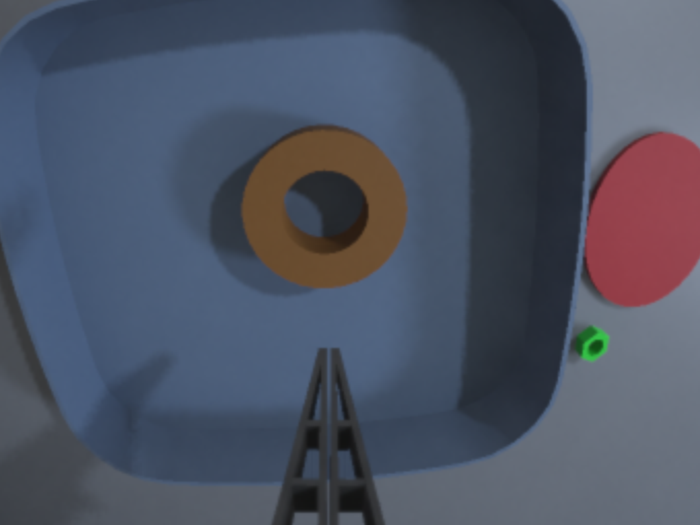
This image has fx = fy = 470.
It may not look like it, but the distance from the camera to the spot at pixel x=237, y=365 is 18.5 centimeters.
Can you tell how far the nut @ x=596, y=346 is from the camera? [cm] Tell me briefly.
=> Measured from the camera, the nut @ x=596, y=346 is 19.8 centimeters away.
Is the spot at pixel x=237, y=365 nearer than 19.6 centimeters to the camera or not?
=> Yes
